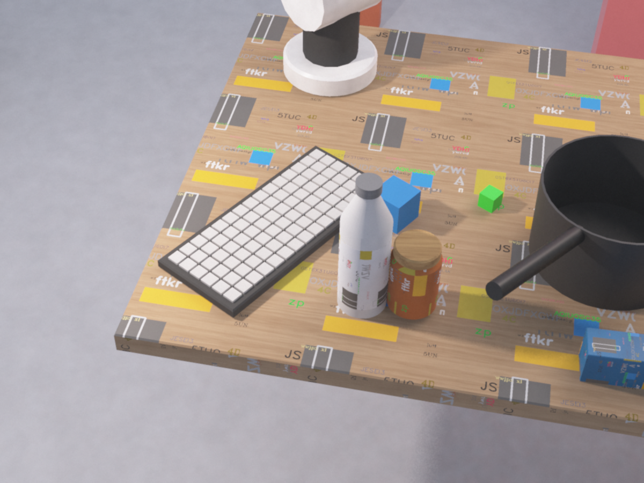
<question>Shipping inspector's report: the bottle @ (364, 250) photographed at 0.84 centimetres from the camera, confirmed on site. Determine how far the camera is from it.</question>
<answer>I think there's been a mix-up: it looks like 115.8 centimetres, not 0.84 centimetres.</answer>
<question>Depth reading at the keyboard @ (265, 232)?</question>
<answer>Around 132 centimetres.</answer>
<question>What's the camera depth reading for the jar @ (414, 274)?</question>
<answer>Around 117.9 centimetres.</answer>
